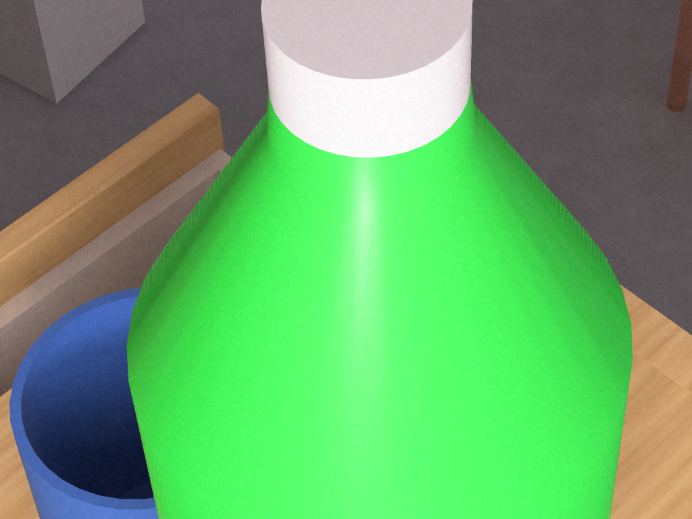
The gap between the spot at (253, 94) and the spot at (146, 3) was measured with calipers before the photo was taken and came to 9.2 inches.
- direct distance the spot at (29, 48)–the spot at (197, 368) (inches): 85.1
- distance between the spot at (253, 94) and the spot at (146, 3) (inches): 9.2
